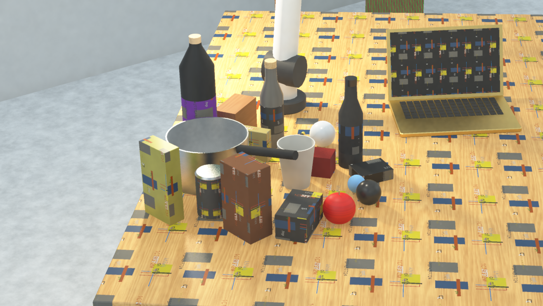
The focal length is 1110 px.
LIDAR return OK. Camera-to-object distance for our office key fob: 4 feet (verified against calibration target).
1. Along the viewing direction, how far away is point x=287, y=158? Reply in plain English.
Close to 8.2 feet.
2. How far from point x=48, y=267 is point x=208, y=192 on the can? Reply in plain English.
That's roughly 5.5 feet.
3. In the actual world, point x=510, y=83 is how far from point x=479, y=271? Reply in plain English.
About 3.3 feet, straight-line.
